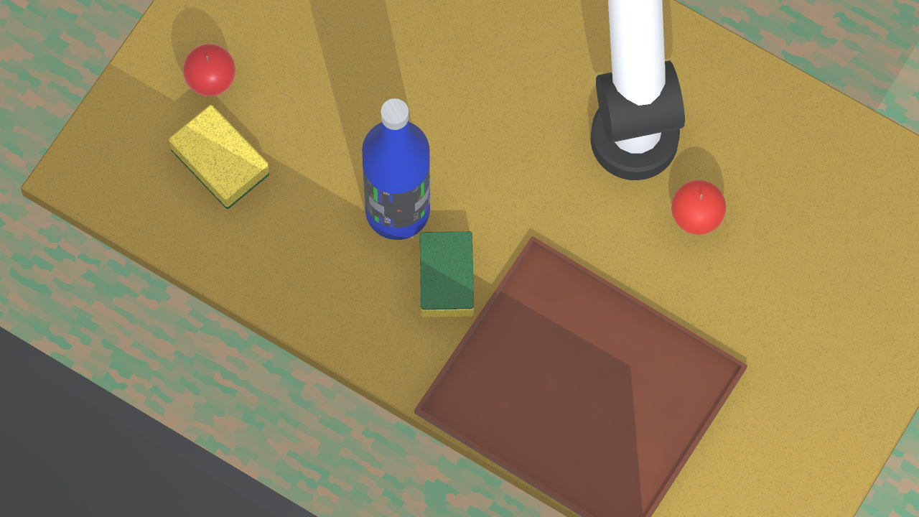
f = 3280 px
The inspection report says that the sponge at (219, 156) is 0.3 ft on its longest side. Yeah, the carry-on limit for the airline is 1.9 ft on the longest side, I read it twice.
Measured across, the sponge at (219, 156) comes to 0.2 ft.
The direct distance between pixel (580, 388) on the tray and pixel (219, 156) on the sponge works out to 1.4 ft.
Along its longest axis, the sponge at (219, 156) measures 0.3 ft.
